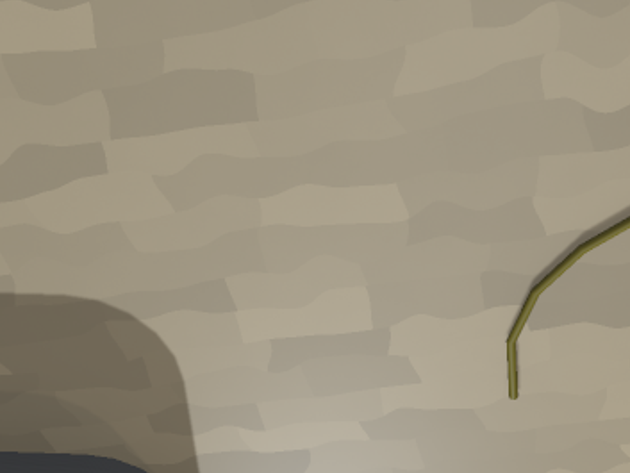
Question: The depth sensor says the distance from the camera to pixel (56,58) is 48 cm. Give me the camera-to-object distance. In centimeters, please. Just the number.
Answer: 48

